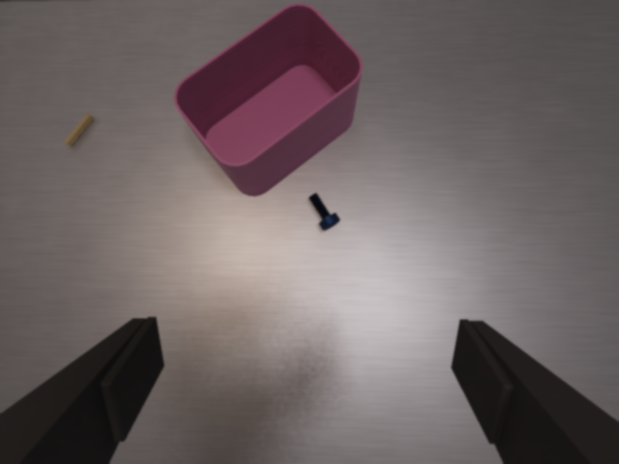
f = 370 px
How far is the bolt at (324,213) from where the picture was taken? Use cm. 33.1 cm
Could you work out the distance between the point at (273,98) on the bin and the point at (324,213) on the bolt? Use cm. 13.1 cm
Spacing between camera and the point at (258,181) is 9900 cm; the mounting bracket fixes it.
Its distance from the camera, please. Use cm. About 31.5 cm, going by the photo. Is 9900 cm a typo?
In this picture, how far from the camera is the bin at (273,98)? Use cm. 36.6 cm
